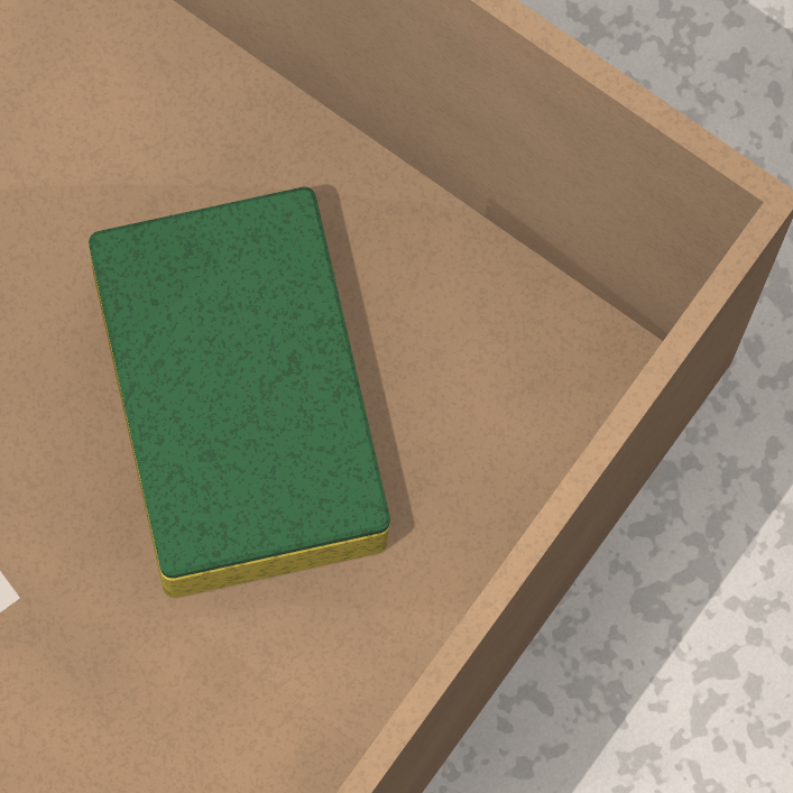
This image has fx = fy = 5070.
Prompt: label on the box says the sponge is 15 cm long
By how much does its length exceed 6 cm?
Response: 9 cm

